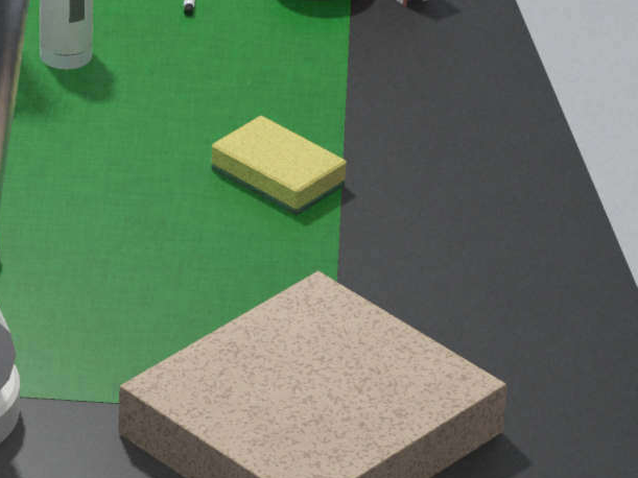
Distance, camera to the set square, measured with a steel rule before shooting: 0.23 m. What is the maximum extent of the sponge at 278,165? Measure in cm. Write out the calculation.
Distance ~ 349.4 cm
Endpoints: (225, 137), (331, 193)
Size in the image = sqrt((331 - 225)**2 + (193 - 137)**2) = 120 px
Focal length ~ 3960 px
True size = distance * size in the image / focal length = 349.4 * 120 / 3960 = 10.6 cm
